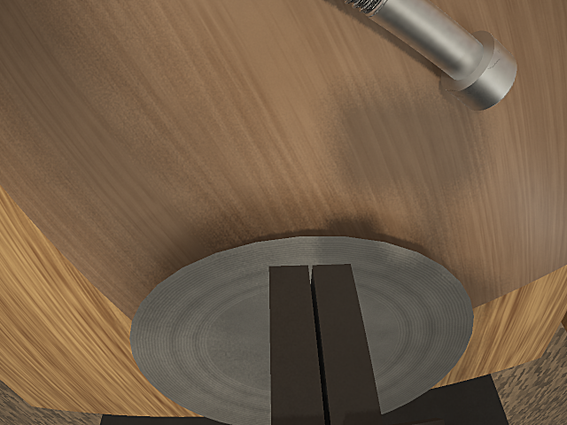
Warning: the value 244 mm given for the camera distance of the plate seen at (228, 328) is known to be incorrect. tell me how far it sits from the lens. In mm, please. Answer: 242 mm
